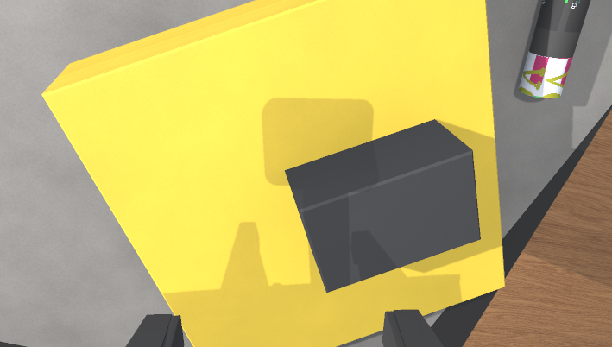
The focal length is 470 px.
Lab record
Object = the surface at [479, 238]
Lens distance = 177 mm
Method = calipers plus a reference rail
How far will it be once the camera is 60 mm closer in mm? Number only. 117
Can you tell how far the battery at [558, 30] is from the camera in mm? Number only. 204
